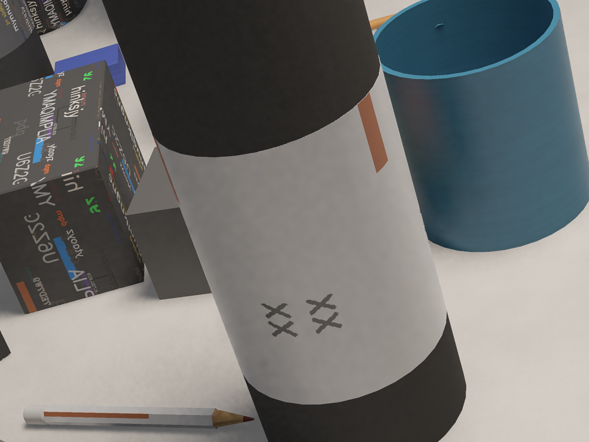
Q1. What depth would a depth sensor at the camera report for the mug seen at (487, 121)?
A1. about 63 centimeters

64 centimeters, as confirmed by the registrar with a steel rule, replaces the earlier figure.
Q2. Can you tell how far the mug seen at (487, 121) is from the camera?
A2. 64 centimeters

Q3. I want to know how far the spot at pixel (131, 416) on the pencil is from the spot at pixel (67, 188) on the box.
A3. about 13.1 centimeters

